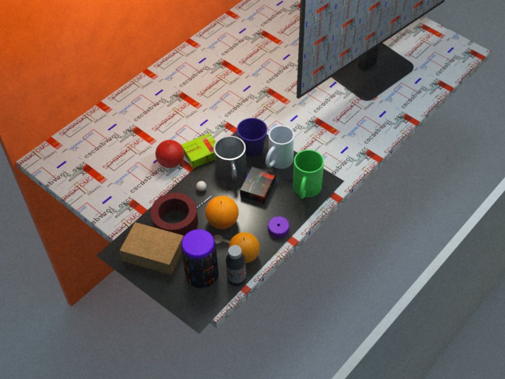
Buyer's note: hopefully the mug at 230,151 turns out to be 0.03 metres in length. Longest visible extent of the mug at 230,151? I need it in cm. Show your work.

Depth ≈ 200.0 cm
Endpoints: (229, 136), (230, 178)
Size in the image = √((230 - 229)² + (178 - 136)²) = 42 px
Focal length ≈ 760 px
Real size = depth × size in the image / focal length = 200.0 × 42 / 760 = 11.1 cm
